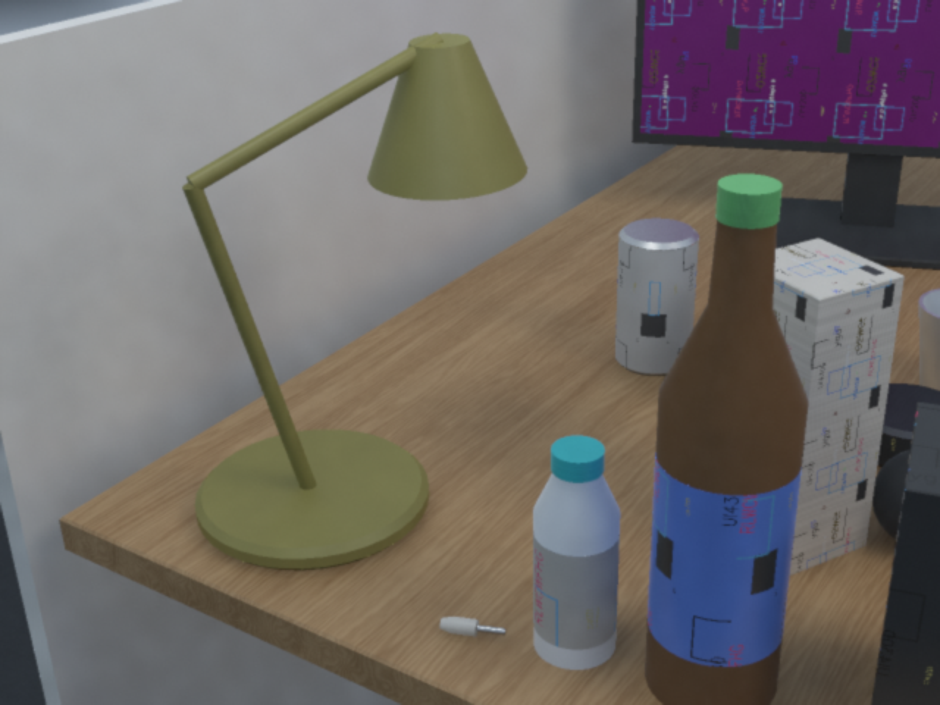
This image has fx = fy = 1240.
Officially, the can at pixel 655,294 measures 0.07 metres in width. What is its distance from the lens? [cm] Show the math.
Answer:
Real size ≈ 7.0 cm (your figure)
Edges: (616, 296), (693, 298)
Apparent size = √((693 − 616)² + (298 − 296)²) = 77 px
Depth = focal length × real size / apparent size = 1240 × 7.0 / 77 = 112.7 cm
